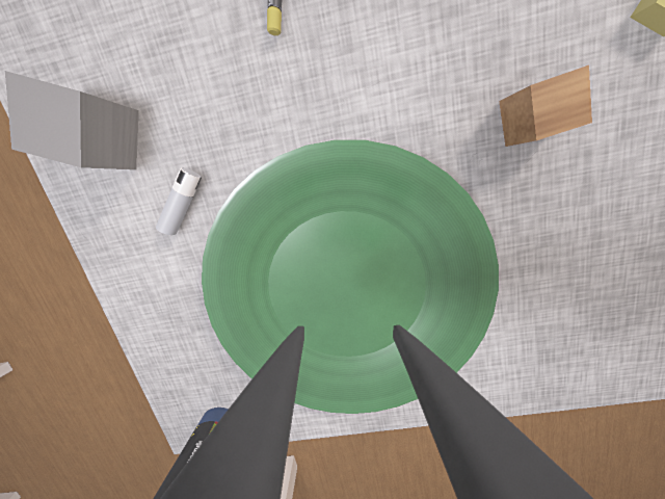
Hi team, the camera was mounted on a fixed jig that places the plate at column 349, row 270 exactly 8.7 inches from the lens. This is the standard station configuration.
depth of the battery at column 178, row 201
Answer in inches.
~7.9 inches
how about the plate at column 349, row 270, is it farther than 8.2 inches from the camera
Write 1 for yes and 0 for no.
1
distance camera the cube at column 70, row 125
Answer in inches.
~6.3 inches
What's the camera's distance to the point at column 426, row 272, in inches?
~8.6 inches
